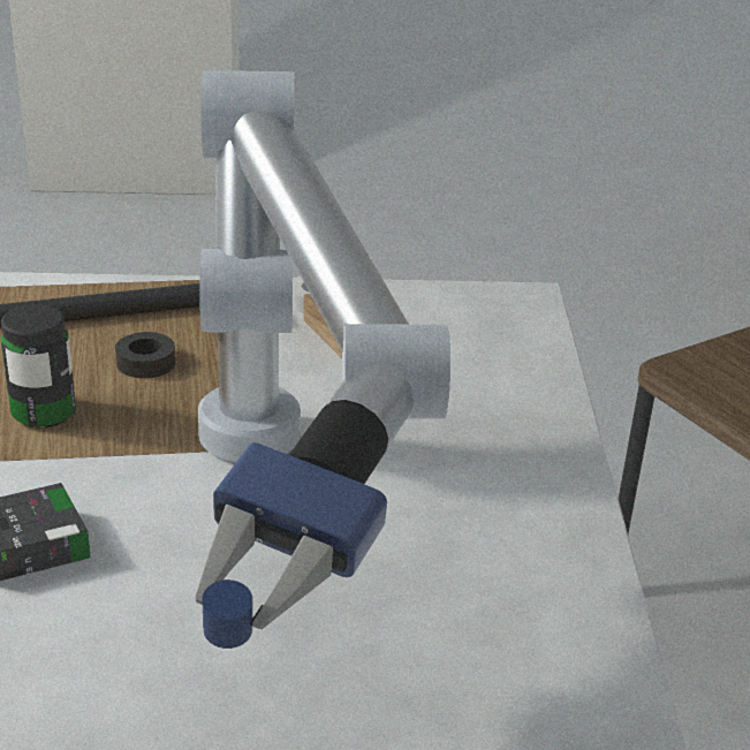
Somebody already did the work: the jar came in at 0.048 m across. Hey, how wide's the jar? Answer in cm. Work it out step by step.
Real span = 4.8 cm (as stated)
So the width is 4.8 cm.
